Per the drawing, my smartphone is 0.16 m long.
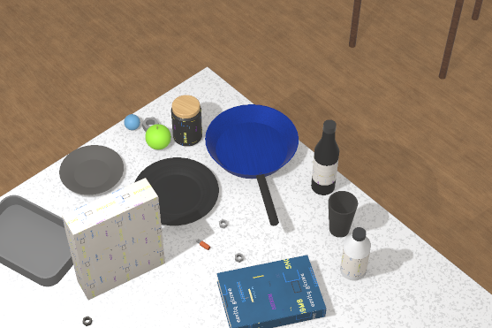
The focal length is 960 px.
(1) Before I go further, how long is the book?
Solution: Somewhere around 0.22 m.
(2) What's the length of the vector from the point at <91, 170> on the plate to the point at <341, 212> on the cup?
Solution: It comes to 0.65 m.
